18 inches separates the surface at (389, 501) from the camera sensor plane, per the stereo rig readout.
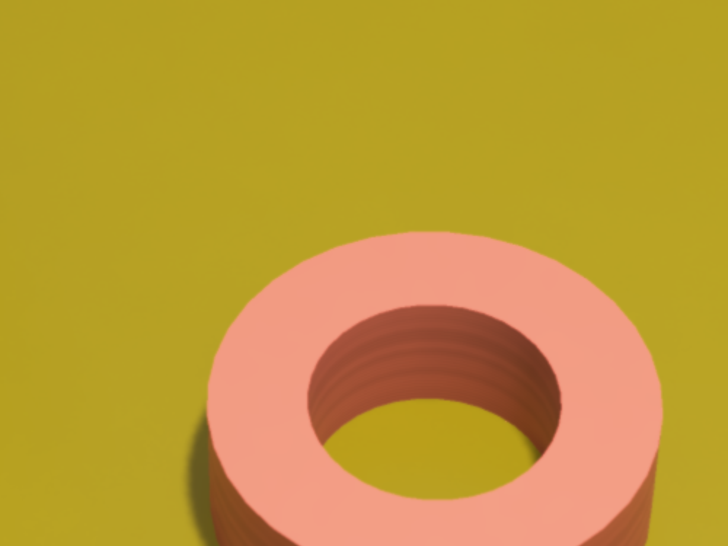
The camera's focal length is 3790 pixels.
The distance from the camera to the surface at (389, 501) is 18 inches.
